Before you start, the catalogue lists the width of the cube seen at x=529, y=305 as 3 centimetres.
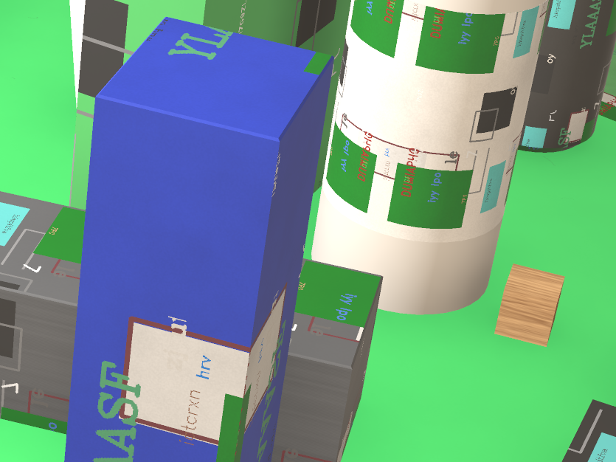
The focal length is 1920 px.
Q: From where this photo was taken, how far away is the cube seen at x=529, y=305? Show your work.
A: True size = 3.0 cm (as stated)
Opposite edges: (502, 298), (555, 311)
Apparent size = √((555 - 502)² + (311 - 298)²) = 55 px
Depth = focal length × true size / apparent size = 1920 × 3.0 / 55 = 104.7 cm
